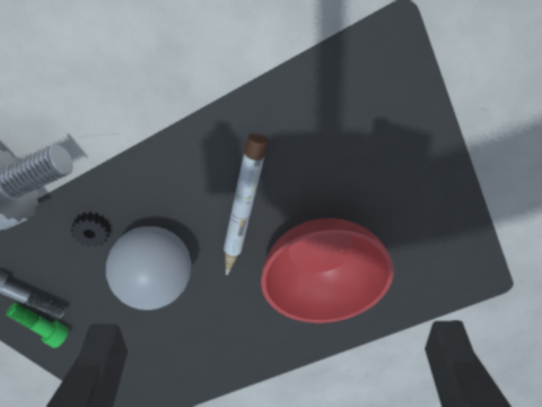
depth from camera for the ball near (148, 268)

It's roughly 303 millimetres from the lens.

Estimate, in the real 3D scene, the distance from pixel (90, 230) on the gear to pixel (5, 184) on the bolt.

About 75 millimetres apart.

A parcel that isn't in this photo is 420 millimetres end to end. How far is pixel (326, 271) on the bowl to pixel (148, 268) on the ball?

Approximately 143 millimetres.

